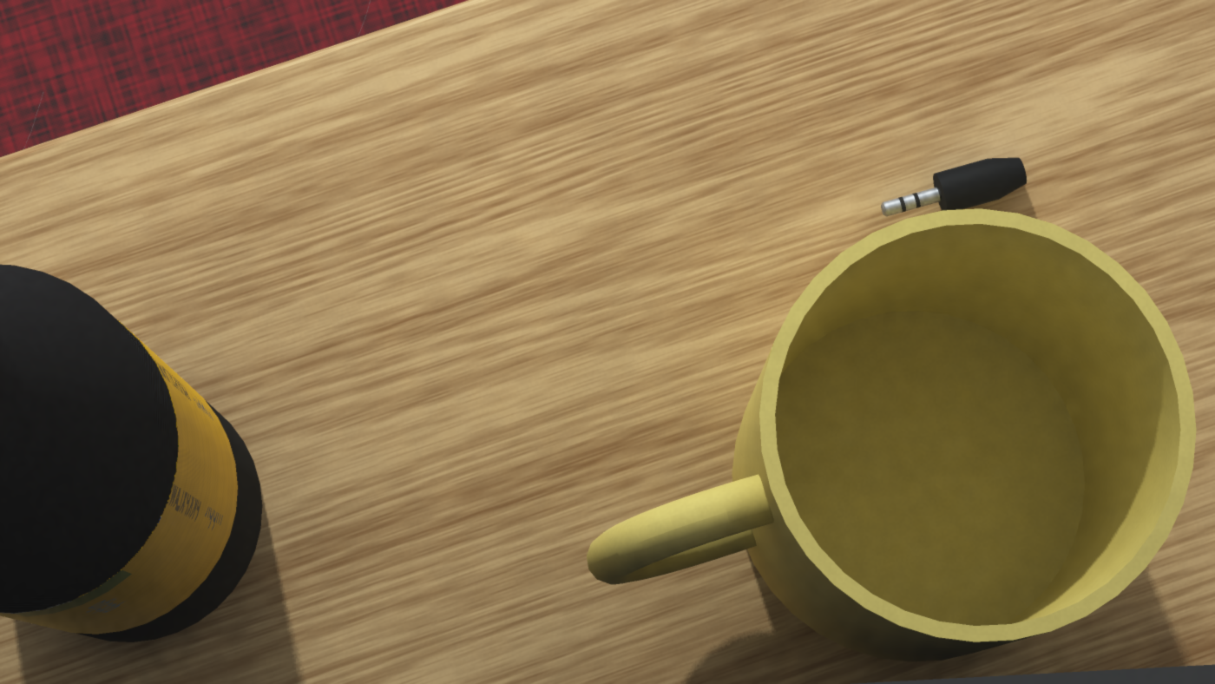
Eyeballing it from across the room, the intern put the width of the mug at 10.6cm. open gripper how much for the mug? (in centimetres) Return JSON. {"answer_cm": 7.8}
